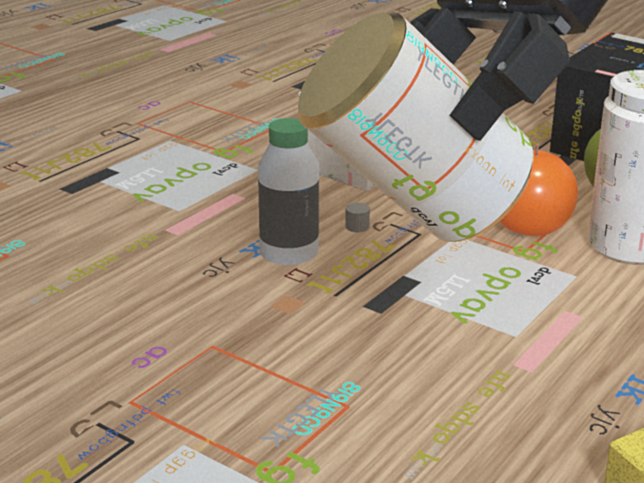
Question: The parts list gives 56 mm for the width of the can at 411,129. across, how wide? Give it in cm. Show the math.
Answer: Actual span = 5.6 cm (your figure)
No estimate is needed, so the answer is 5.6 cm.
